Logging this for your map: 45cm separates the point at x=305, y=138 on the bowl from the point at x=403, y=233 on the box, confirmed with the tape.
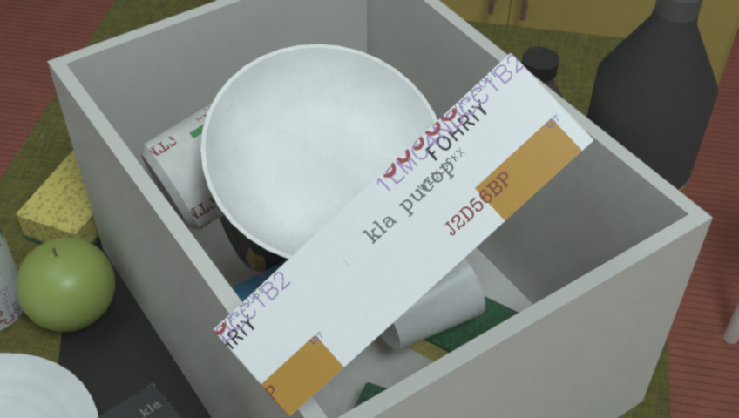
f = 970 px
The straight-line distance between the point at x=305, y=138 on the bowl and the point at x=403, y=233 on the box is 45cm.
